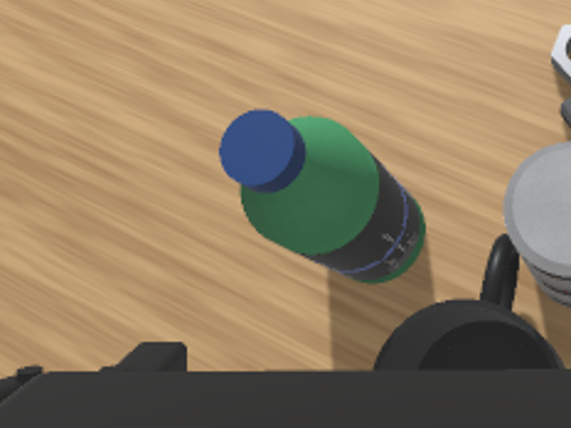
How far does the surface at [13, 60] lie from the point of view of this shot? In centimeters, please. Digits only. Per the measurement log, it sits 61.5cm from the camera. 61.5
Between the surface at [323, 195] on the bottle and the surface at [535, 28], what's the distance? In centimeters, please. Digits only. 21.3
